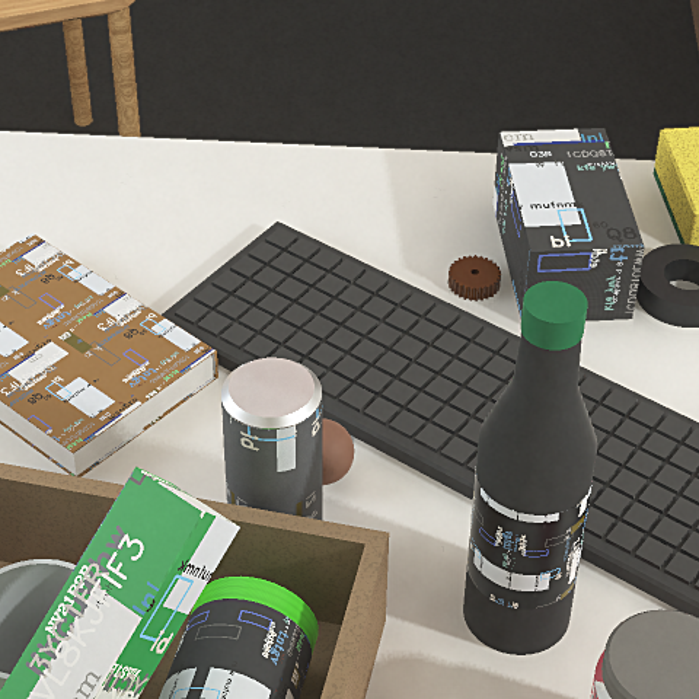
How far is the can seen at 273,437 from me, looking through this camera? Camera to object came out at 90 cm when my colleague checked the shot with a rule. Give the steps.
Distance from the camera = 90.0 cm, as given
So the depth is 90.0 cm.
